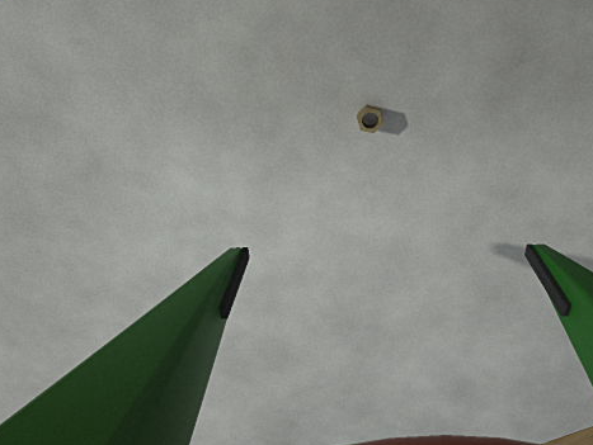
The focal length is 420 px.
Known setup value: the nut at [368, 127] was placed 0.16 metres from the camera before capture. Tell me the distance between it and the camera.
0.16 metres
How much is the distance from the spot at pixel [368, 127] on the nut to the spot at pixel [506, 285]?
0.104 metres
